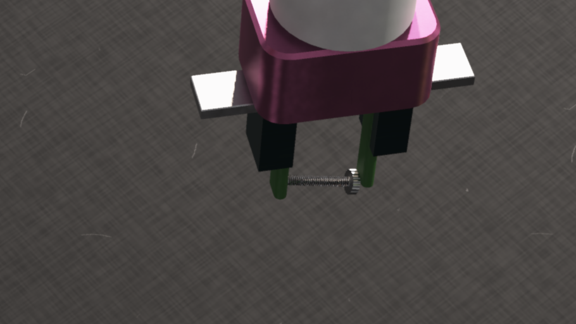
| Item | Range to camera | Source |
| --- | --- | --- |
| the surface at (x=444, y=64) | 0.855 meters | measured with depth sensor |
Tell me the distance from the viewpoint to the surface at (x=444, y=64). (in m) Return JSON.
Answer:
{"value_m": 0.855}
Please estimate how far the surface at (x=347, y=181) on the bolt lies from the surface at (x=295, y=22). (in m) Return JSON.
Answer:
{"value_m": 0.104}
